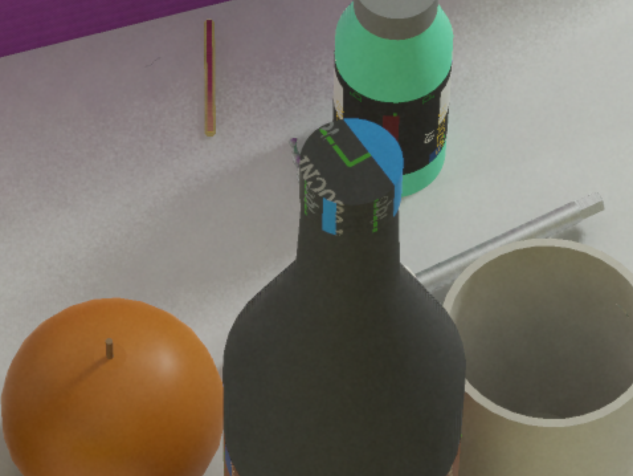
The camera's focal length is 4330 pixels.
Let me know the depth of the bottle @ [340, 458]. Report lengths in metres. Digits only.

1.32

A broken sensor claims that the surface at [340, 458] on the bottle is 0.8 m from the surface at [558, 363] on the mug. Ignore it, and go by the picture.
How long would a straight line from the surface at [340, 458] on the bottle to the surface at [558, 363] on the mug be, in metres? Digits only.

0.21

